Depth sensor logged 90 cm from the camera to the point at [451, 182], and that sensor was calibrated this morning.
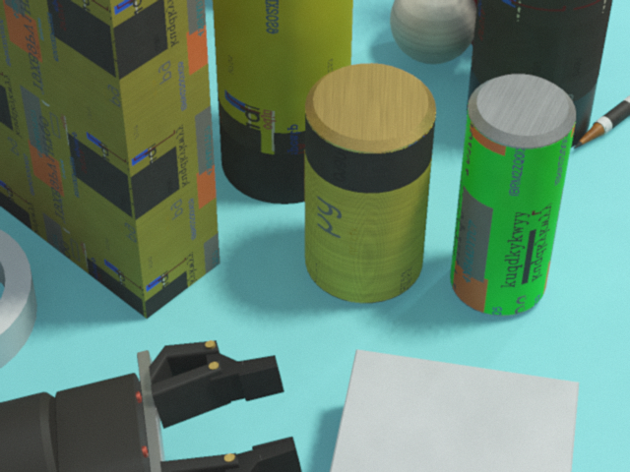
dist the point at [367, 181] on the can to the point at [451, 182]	14.8 cm.
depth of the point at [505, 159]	74.1 cm.
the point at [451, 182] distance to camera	90 cm.
